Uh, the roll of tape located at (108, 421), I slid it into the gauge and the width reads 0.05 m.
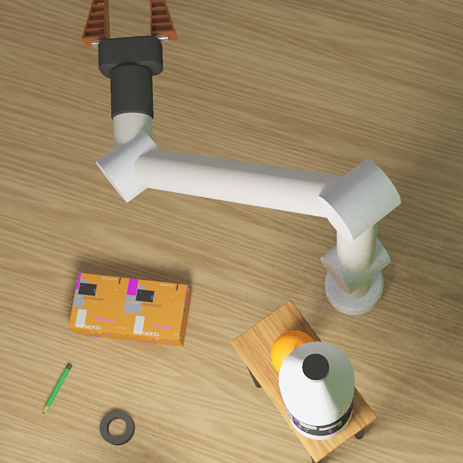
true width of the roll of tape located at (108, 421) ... 0.05 m
